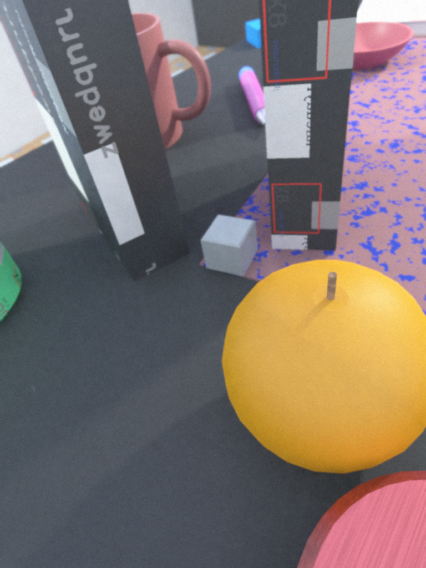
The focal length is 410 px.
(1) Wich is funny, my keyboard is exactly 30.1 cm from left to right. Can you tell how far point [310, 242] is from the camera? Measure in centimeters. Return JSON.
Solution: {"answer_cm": 24.2}
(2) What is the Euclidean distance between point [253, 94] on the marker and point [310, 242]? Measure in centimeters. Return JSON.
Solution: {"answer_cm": 20.6}
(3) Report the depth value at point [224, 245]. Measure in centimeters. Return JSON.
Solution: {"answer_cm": 22.6}
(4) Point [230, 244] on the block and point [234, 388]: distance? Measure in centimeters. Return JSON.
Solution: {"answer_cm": 10.2}
